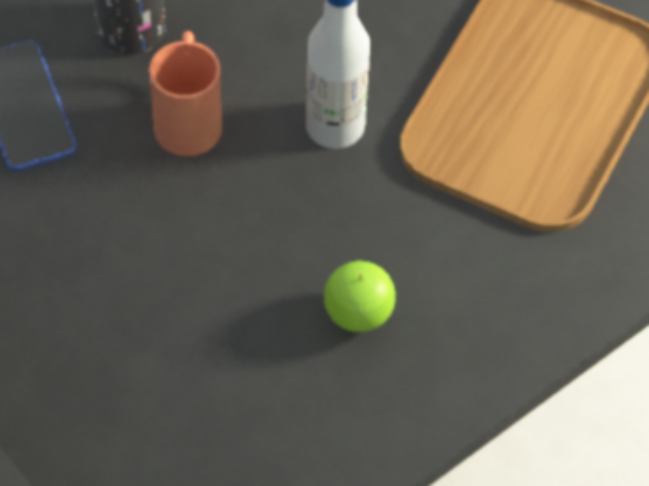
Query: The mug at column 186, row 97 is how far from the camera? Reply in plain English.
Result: The mug at column 186, row 97 sits 7.3 feet from the camera.
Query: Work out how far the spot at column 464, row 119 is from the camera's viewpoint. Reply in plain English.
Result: The range from the camera to the spot at column 464, row 119 is 7.6 feet.
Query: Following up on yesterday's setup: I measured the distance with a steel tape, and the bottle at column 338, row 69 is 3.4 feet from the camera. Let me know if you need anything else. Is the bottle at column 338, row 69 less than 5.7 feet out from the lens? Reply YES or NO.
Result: YES
